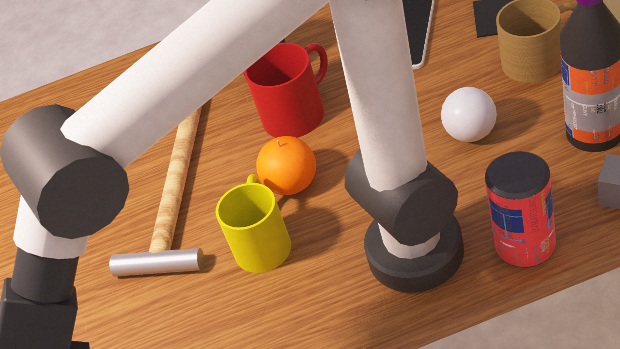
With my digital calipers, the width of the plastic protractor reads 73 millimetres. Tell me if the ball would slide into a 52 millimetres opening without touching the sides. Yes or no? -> no
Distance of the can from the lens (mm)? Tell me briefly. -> Approximately 1060 millimetres.
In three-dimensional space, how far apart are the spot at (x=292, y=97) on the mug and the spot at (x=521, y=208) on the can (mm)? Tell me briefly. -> roughly 366 millimetres
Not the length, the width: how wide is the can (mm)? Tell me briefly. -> 64 millimetres or so.
